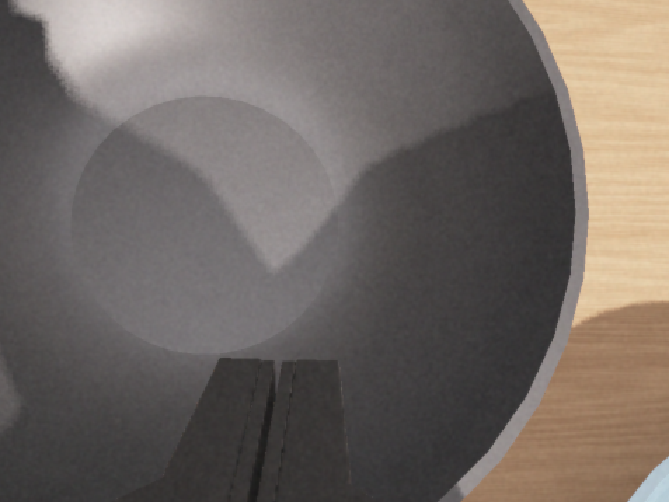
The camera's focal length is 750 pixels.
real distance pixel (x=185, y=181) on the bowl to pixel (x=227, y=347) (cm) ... 4.3
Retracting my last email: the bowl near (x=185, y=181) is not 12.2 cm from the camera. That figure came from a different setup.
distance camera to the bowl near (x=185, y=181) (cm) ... 18.9
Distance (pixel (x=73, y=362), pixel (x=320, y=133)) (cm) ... 8.3
